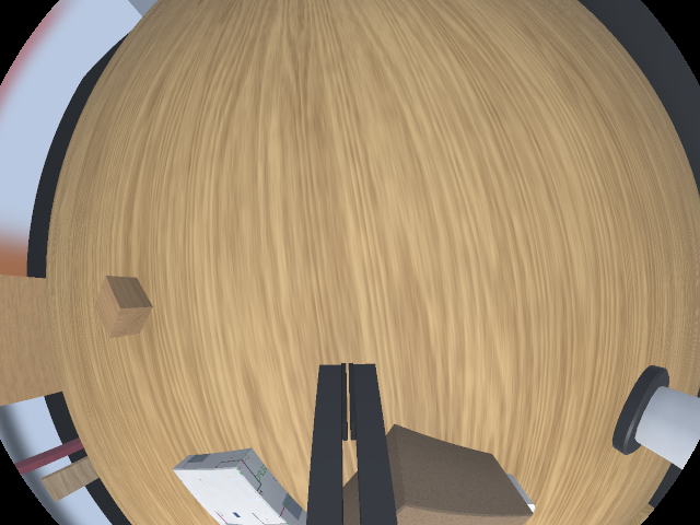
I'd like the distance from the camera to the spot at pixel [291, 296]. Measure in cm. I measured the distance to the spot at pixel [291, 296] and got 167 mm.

16.7 centimetres

